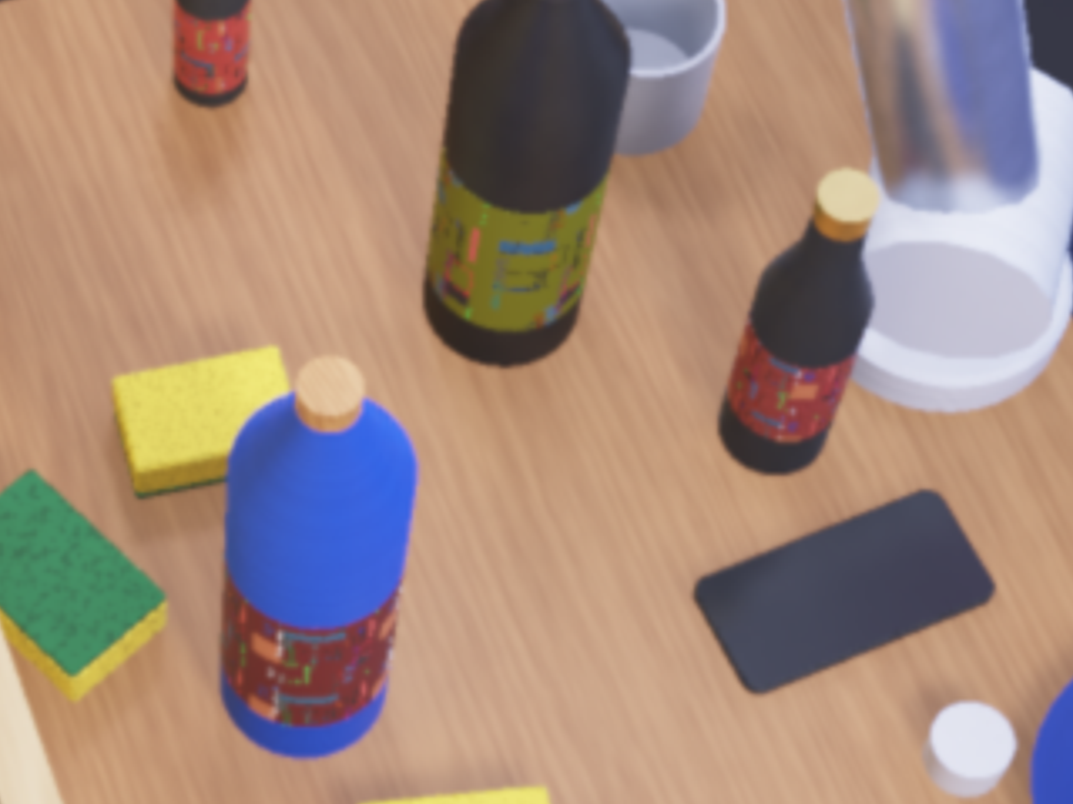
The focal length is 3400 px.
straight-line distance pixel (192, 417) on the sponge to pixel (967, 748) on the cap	0.44 meters
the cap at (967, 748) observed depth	1.74 meters
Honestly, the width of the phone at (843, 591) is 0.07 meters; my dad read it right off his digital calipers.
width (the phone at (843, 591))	0.07 meters
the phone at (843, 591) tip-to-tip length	0.15 meters
